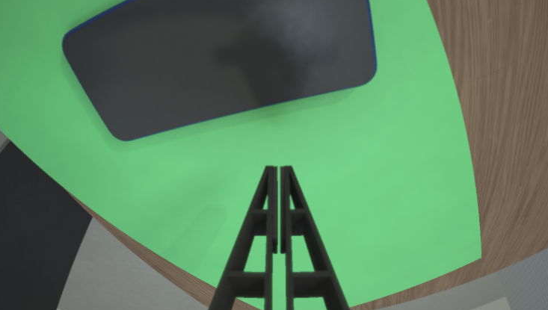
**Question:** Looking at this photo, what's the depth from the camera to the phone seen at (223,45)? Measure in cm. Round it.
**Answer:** 13 centimetres.

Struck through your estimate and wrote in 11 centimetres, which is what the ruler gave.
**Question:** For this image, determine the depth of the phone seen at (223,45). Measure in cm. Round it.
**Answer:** 11 centimetres.

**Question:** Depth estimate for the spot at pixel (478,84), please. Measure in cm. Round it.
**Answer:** 13 centimetres.

